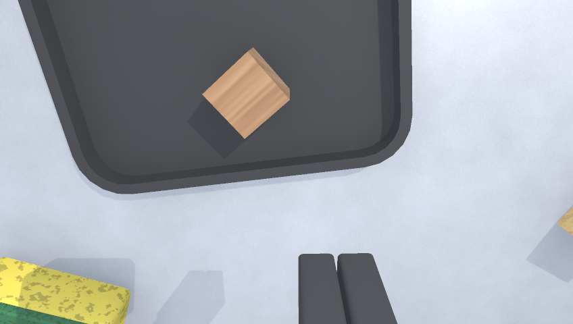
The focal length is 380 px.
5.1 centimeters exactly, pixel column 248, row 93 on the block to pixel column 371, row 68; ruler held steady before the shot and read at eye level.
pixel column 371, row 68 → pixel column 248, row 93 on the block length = 5.1 centimeters
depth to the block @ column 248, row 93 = 12.7 centimeters
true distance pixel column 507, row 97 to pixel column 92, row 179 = 17.1 centimeters
